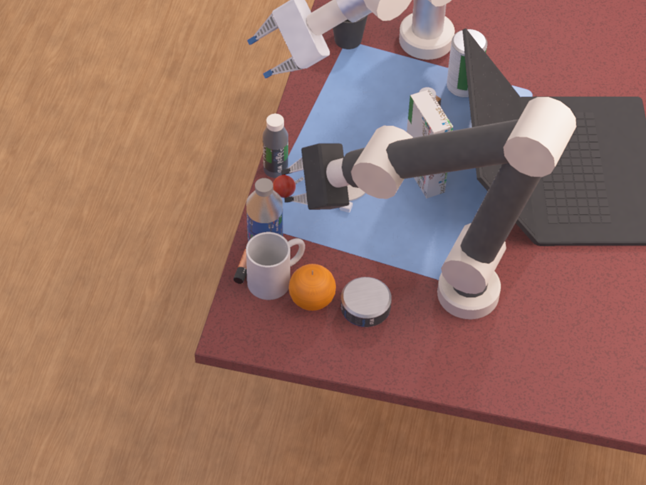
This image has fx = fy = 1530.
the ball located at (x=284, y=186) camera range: 261 centimeters
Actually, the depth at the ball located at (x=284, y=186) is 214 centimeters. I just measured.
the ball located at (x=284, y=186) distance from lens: 214 centimeters
